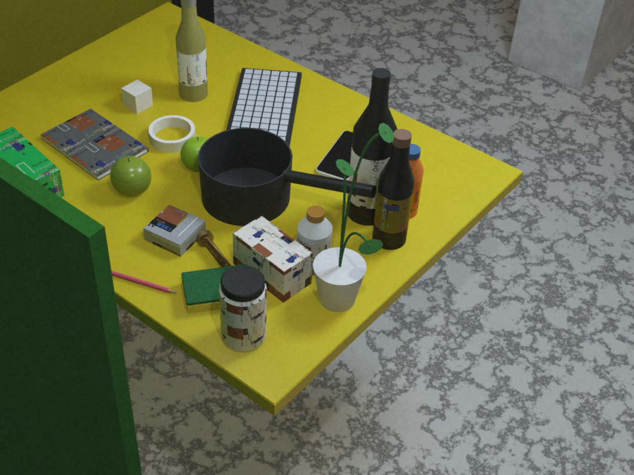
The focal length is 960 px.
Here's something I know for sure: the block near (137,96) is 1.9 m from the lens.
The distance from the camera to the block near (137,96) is 1.9 m.
